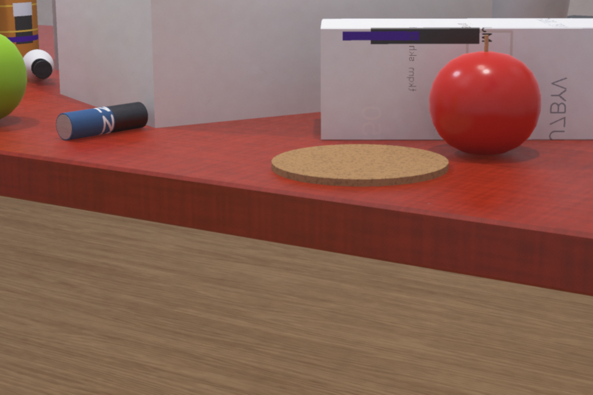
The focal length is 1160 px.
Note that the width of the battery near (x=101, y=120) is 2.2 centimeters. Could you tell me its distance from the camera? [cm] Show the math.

Physical span ≈ 2.2 cm (your figure)
Opposite edges: (99, 107), (104, 134)
Apparent span = sqrt((104 - 99)^2 + (134 - 107)^2) = 27 px
Depth = focal length * physical span / apparent span = 1160 * 2.2 / 27 = 94.5 cm
